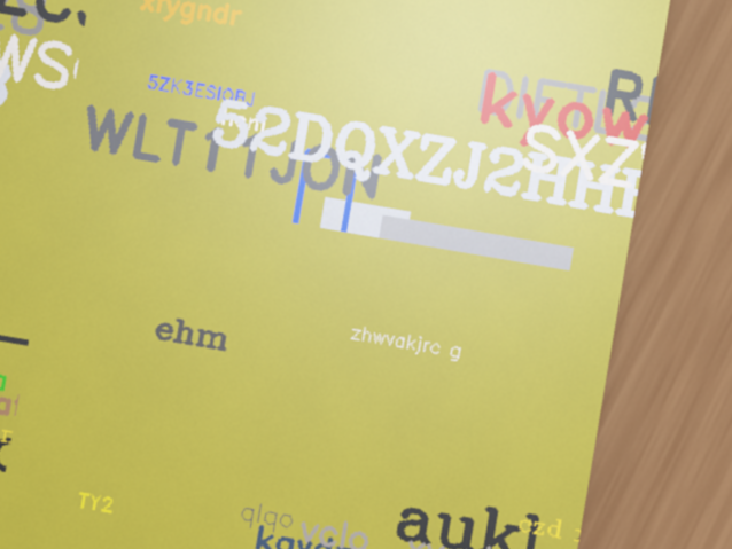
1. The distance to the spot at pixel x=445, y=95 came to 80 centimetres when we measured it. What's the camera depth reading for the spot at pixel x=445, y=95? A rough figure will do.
80 centimetres.
